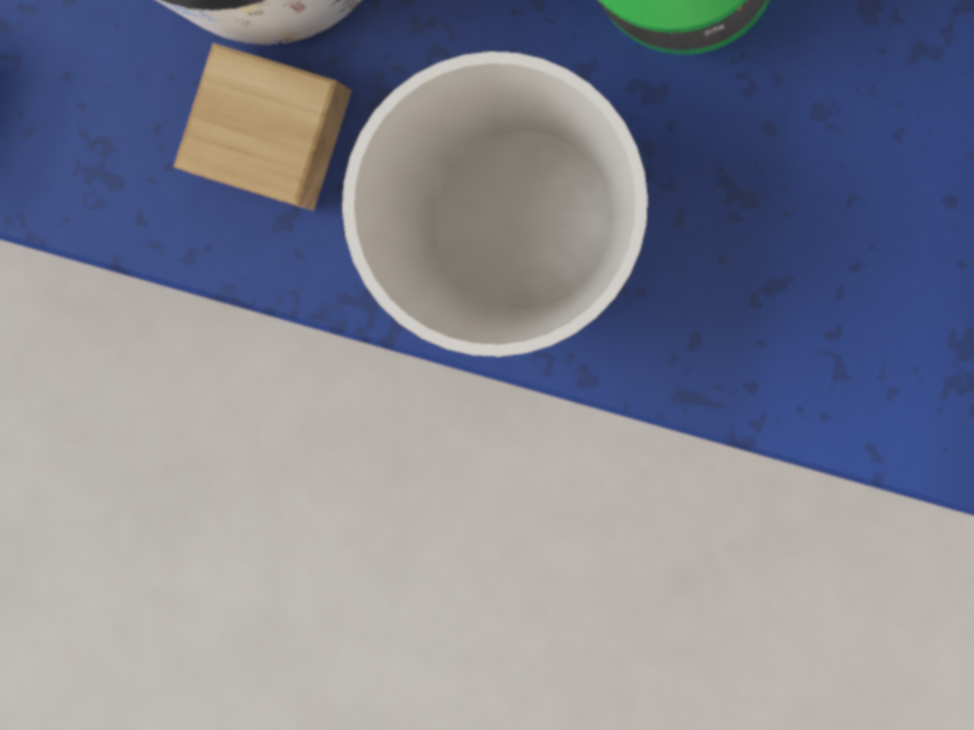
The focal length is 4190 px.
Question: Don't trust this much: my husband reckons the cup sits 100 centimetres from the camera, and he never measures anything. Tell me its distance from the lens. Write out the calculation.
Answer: Physical size ≈ 8.3 cm
Edge pixels: (343, 203), (645, 203)
Size in pixels = 645 − 343 = 302 px
Depth = focal length × physical size ÷ size in pixels = 4190 × 8.3 ÷ 302 = 115.2 cm
